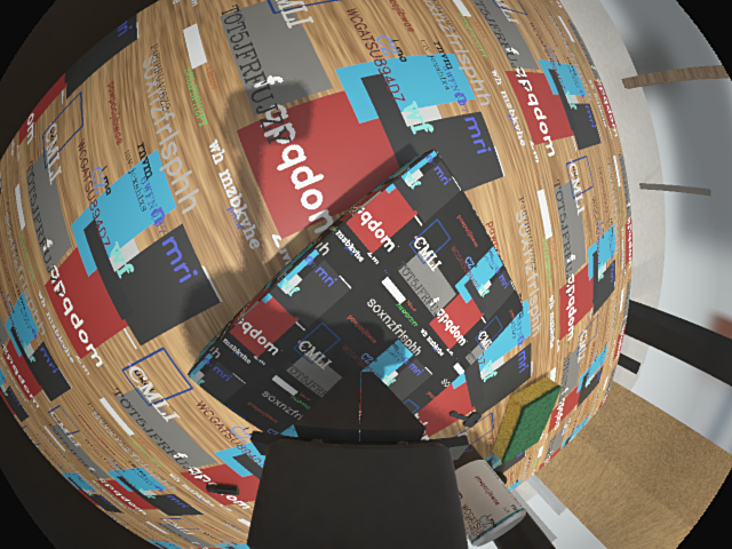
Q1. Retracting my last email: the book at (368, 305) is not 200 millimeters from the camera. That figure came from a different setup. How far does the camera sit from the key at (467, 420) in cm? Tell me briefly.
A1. Somewhere near 23.5cm.

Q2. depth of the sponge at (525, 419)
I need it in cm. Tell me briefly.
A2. Roughly 22.9cm from the viewpoint.

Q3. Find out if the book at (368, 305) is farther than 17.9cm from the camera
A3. No

